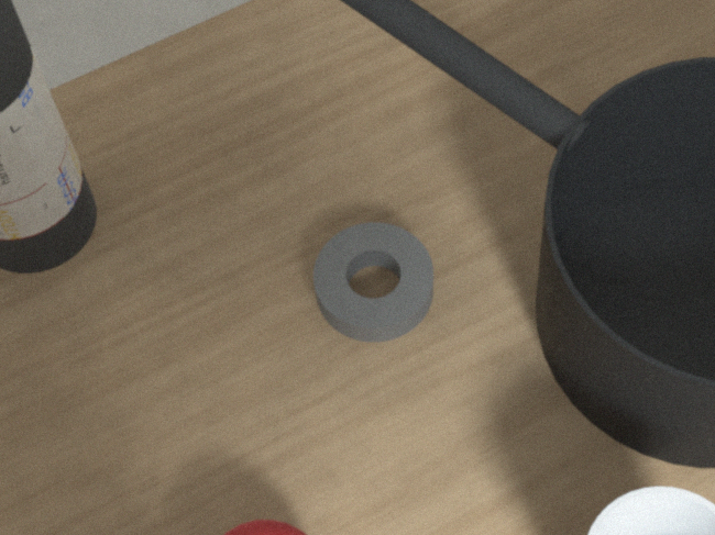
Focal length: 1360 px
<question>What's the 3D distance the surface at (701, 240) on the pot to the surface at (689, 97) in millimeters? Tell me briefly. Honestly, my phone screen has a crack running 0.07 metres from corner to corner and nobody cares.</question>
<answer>They're about 94 millimeters apart.</answer>
